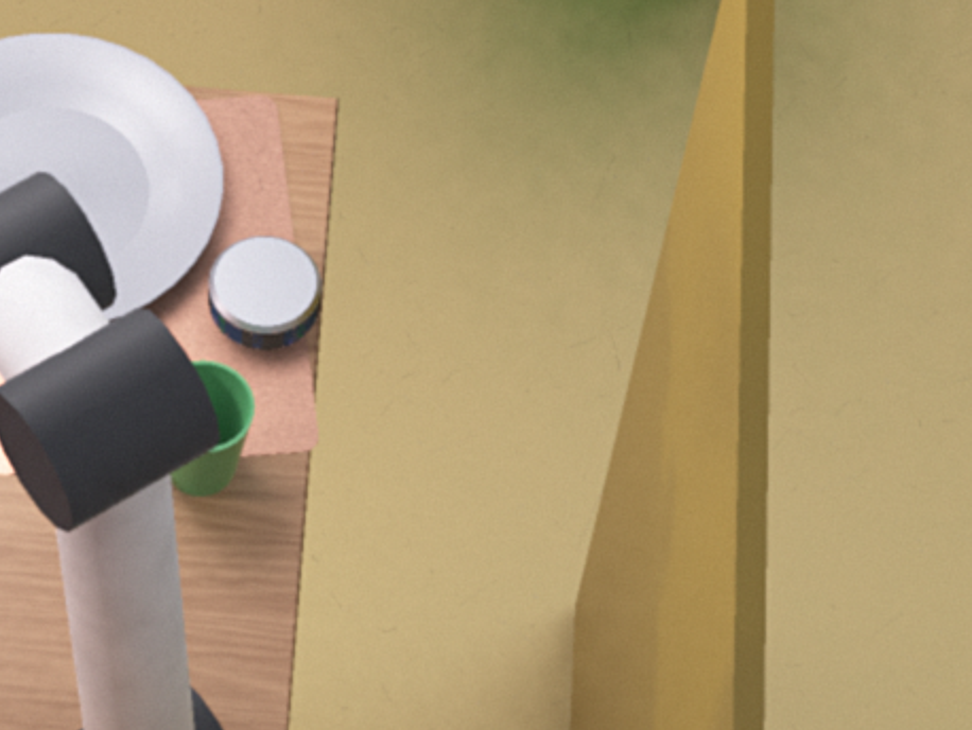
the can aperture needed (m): 0.08
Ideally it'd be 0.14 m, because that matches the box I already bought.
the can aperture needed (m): 0.08
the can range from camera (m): 2.98
